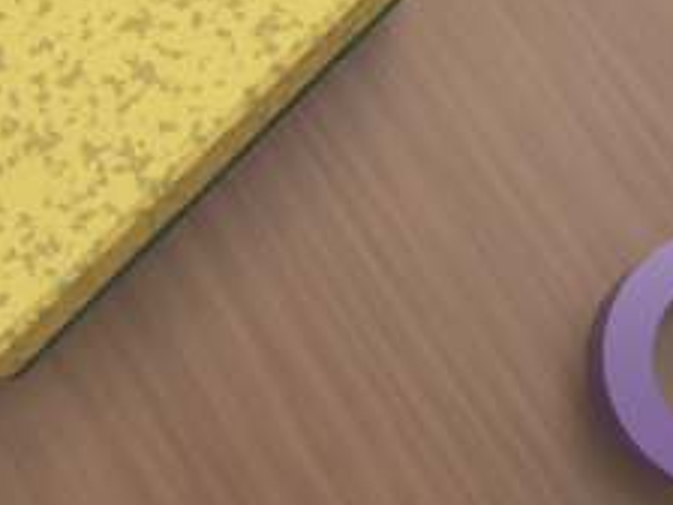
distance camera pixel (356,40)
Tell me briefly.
27.1 cm or so.
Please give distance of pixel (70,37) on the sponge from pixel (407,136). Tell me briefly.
About 7 cm.
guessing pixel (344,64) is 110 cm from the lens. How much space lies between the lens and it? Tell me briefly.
Its depth is about 27.5 cm.
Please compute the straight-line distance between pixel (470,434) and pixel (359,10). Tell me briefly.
About 8.5 cm.
